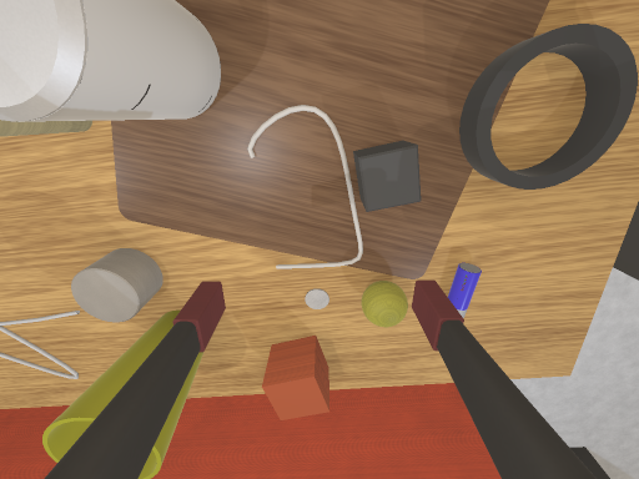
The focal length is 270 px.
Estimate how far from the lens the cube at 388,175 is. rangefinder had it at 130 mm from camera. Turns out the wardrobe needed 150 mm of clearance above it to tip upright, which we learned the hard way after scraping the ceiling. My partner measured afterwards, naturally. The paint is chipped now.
130 mm
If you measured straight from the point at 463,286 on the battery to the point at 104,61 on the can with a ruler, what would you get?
195 mm
